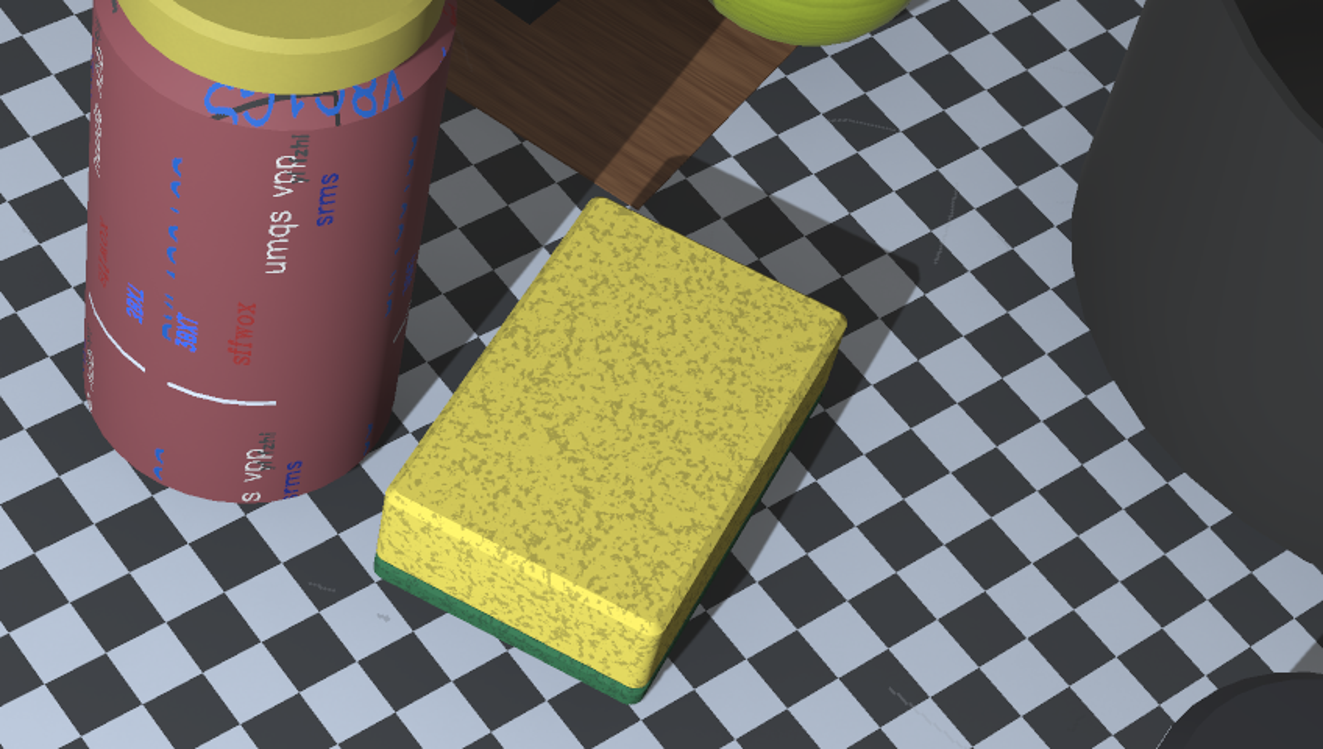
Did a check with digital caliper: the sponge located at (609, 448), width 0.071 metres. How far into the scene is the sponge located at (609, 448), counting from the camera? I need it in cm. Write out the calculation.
True size = 7.1 cm (given)
Opposite edges: (475, 364), (744, 524)
Apparent size = √((744 − 475)² + (524 − 364)²) = 313 px
Focal length ≈ 3010 px
Distance from the camera = focal length × true size / apparent size = 3010 × 7.1 / 313 = 68.3 cm
